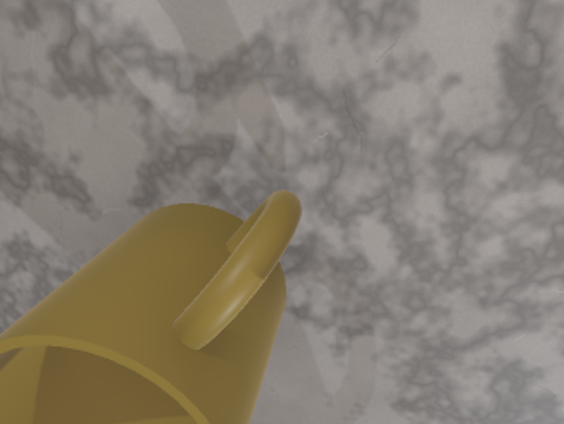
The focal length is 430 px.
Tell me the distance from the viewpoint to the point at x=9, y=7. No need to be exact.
Roughly 16 cm.
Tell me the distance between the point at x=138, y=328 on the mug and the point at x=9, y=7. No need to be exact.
About 13 cm.
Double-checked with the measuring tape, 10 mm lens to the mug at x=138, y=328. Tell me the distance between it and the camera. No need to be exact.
I think there's been a mix-up: it looks like 10 cm, not 10 mm.
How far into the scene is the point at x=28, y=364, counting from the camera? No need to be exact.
The depth is 13 cm.
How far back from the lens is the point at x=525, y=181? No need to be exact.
About 15 cm.
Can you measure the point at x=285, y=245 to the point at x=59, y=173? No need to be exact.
That's roughly 12 cm.
